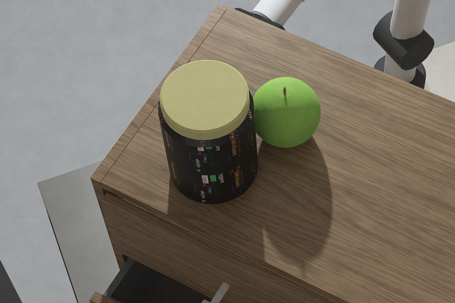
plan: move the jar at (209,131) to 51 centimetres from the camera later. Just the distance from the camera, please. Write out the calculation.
Actual size ≈ 8.5 cm
Endpoints: (162, 135), (255, 128)
Size in pixels = √((255 − 162)² + (135 − 128)²) = 93 px
Focal length ≈ 1130 px
Distance from the camera = focal length × actual size / size in pixels = 1130 × 8.5 / 93 = 103.3 cm
